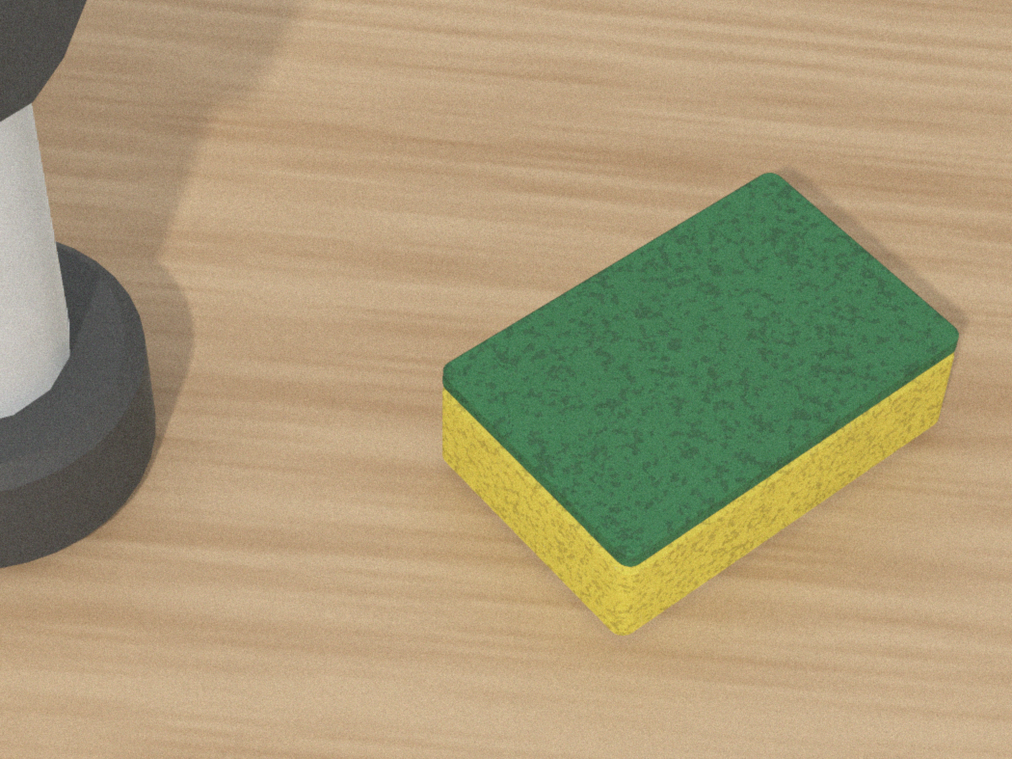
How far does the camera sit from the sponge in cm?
56.1 centimeters
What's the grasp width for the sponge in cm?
7.1 centimeters
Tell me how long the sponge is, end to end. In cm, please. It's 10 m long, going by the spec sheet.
10 m can't be right. It looks like about 10.5 centimeters.
